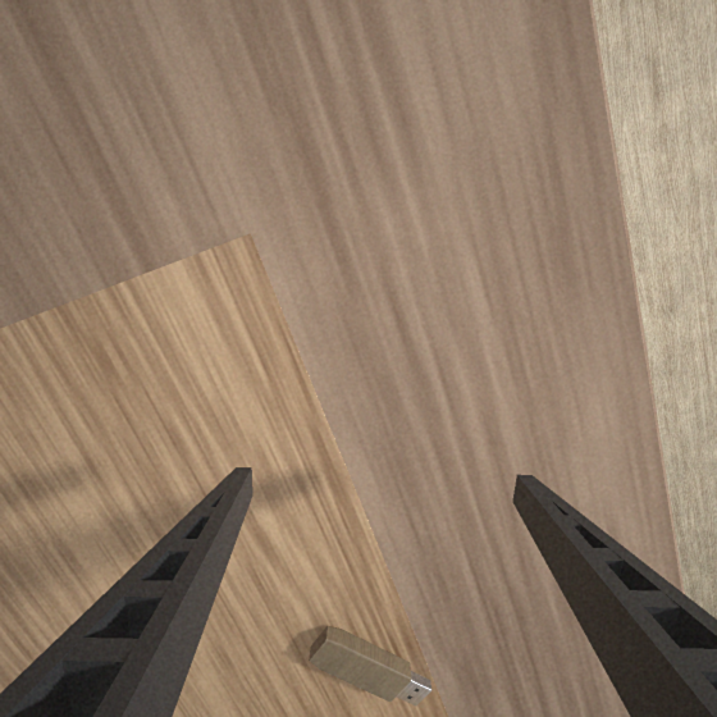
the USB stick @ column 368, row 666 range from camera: 168mm
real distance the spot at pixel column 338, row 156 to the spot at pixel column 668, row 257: 1183mm
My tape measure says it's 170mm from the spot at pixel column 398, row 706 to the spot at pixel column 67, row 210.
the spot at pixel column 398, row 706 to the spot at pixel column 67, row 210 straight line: 170mm
